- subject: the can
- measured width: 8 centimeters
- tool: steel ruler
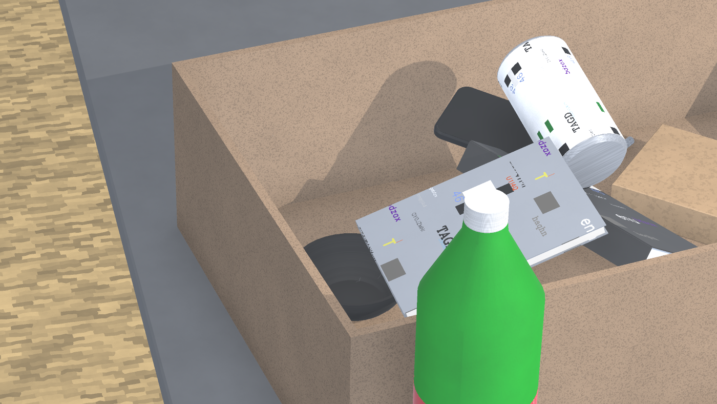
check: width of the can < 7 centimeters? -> No.
